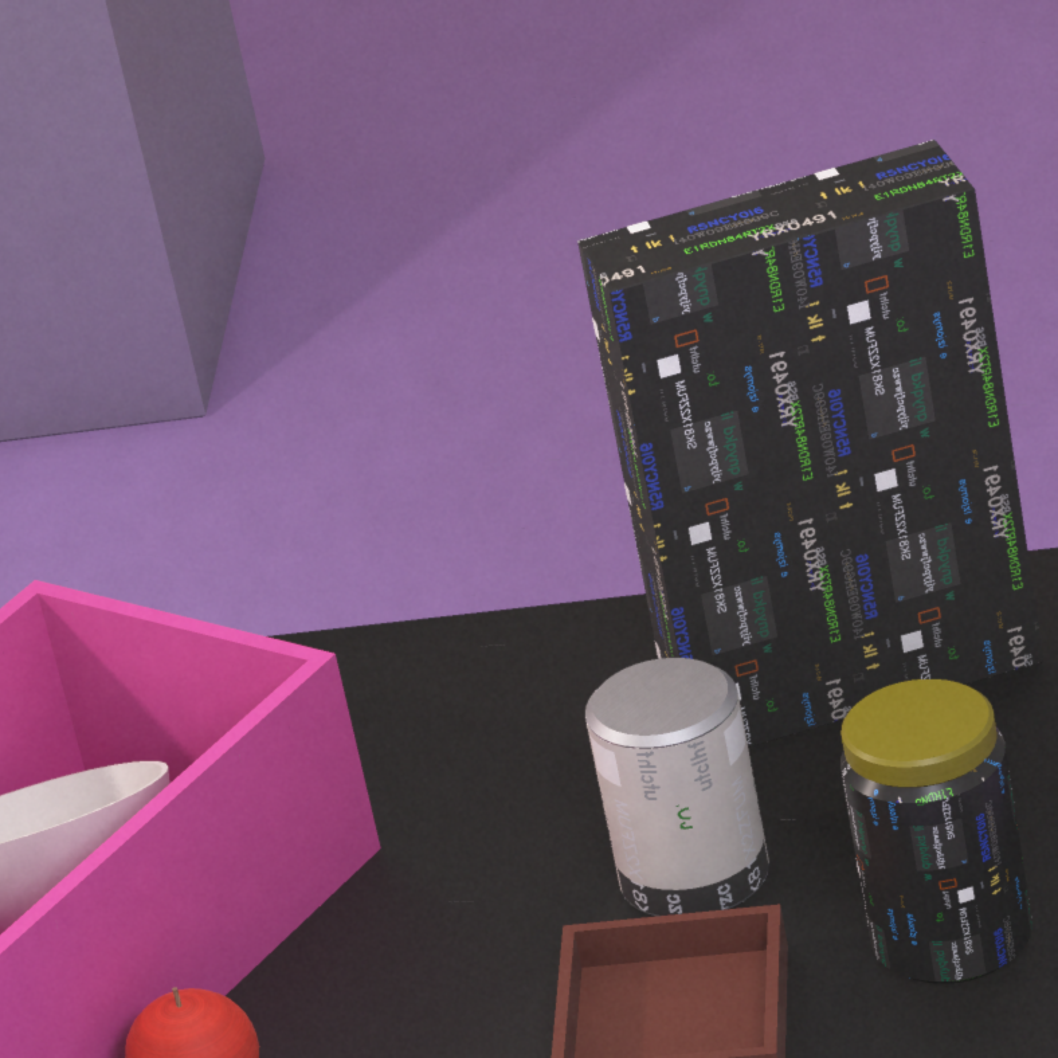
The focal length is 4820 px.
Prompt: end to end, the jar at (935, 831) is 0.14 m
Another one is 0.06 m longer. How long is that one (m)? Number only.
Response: 0.2

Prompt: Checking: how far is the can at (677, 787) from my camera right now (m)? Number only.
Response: 2.25

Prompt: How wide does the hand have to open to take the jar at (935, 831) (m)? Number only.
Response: 0.07

